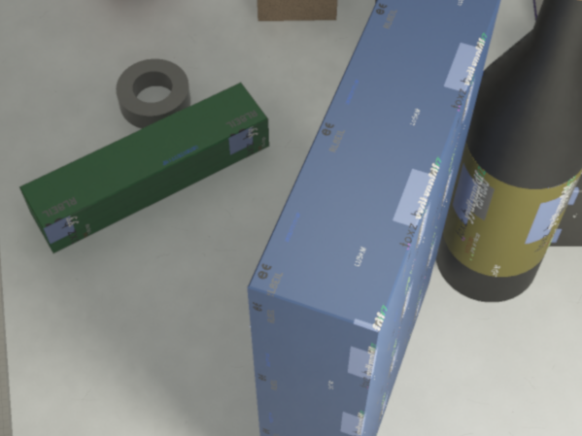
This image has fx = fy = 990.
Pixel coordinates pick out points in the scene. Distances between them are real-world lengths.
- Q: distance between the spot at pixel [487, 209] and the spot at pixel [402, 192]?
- roughly 224 millimeters
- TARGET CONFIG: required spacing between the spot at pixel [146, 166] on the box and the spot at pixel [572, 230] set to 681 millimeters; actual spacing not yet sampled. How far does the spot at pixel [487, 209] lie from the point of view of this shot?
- 620 millimeters or so.
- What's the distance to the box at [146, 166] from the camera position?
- I'd say 732 millimeters.
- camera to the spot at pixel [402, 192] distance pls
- Roughly 409 millimeters.
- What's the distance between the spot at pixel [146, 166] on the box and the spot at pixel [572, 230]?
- The distance is about 315 millimeters.
